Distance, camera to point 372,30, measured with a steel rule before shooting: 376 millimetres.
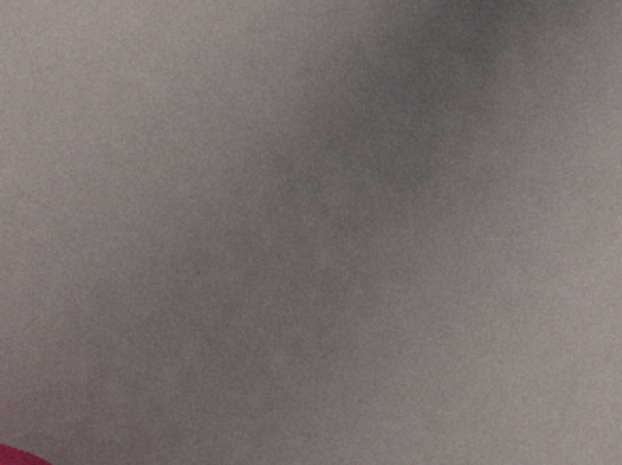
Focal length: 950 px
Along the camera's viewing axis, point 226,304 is 360 millimetres out.
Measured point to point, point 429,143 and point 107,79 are 128 millimetres apart.
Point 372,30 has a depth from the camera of 376 millimetres.
